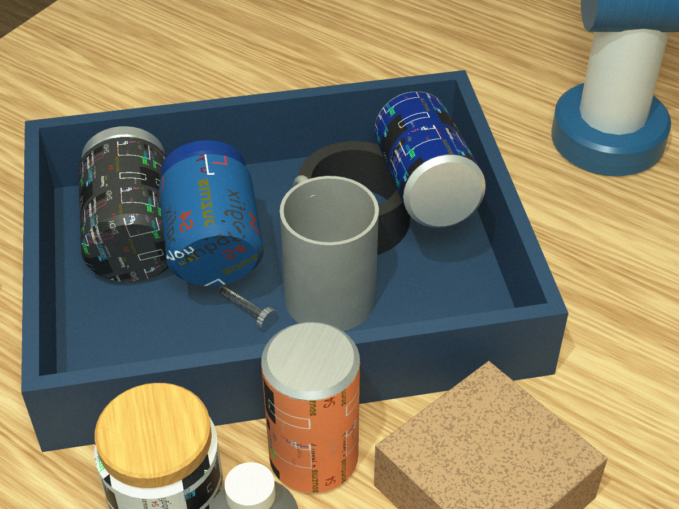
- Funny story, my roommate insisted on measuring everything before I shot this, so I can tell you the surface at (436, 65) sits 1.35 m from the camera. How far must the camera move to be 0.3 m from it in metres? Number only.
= 1.05
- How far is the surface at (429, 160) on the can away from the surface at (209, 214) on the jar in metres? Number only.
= 0.2
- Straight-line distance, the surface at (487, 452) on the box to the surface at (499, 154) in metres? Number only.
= 0.33
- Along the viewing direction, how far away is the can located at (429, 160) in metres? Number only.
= 1
